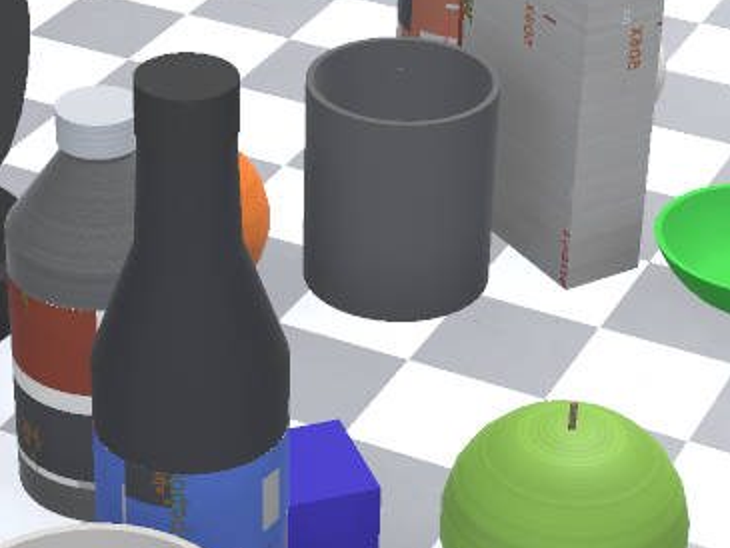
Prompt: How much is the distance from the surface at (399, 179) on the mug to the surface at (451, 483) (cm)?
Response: 18.5

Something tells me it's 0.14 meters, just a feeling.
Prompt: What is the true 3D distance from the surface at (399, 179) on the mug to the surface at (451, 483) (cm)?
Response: 18.5

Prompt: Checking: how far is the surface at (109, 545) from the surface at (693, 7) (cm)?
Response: 64

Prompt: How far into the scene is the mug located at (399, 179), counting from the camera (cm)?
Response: 95.8

